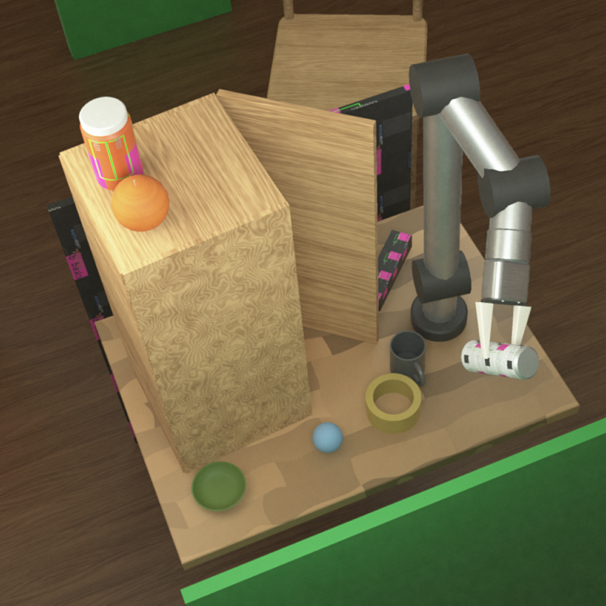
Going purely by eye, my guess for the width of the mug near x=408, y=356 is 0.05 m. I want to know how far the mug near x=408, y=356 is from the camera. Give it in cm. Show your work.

Physical size ≈ 6.6 cm
Endpoints: (389, 358), (425, 358)
Apparent size = 425 − 389 = 36 px
Focal length ≈ 1120 px
Distance = focal length × physical size / apparent size = 1120 × 6.6 / 36 = 205.3 cm
